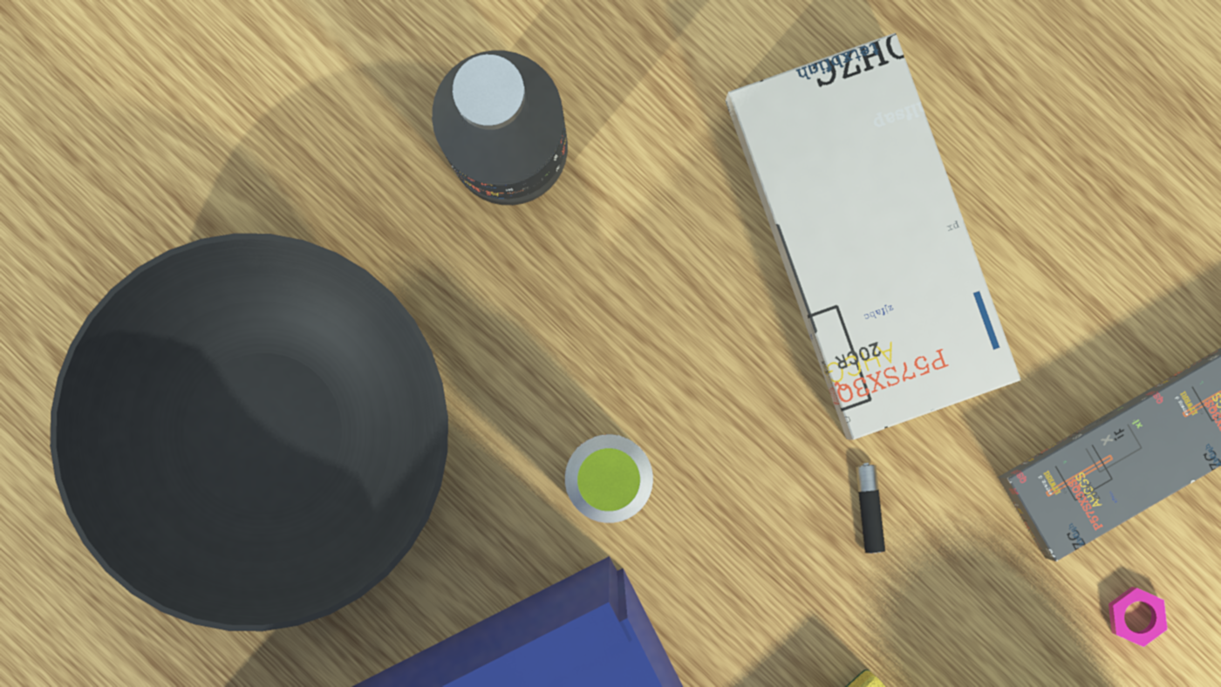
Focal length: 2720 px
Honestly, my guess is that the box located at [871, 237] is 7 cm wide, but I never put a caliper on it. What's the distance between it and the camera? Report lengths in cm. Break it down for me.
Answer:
Real size ≈ 9.1 cm
Edge pixels: (785, 268), (958, 206)
Size in the image = √((958 − 785)² + (268 − 206)²) = 184 px
Distance from the camera = focal length × real size / size in the image = 2720 × 9.1 / 184 = 134.5 cm
